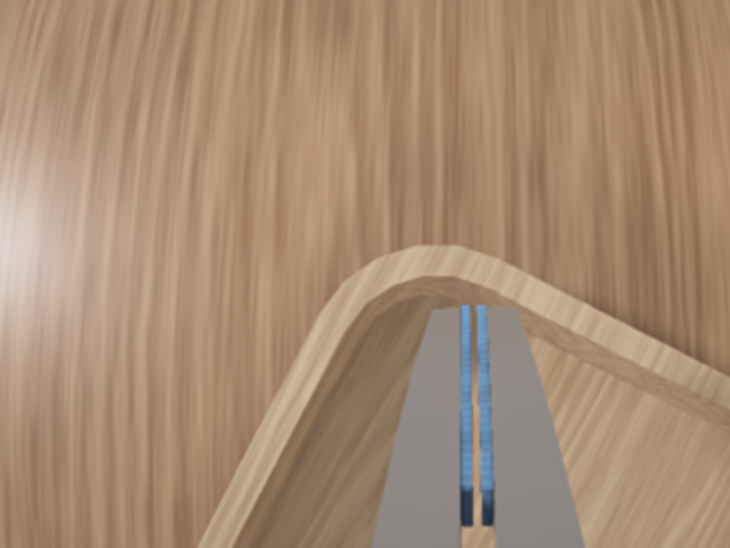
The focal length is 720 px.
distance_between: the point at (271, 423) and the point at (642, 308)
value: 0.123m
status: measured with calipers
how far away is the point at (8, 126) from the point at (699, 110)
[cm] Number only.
24.8
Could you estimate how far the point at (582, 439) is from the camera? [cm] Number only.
21.2
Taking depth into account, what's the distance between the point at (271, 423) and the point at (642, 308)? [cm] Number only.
12.3
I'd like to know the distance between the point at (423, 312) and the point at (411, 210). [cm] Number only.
3.3
